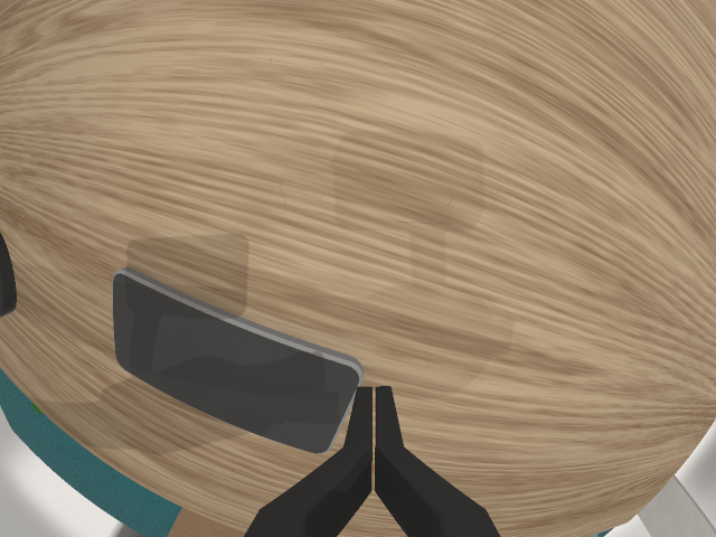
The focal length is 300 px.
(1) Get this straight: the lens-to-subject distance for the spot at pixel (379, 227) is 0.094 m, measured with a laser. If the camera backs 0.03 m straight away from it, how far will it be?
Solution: 0.124 m.
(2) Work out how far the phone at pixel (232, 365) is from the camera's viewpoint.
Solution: Around 0.103 m.
